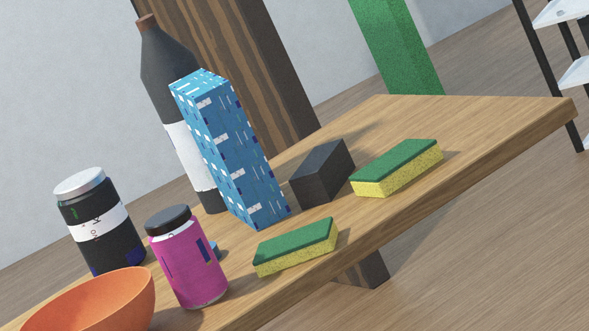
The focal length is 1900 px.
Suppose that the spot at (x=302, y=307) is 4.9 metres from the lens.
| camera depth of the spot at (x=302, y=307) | 4.9 metres |
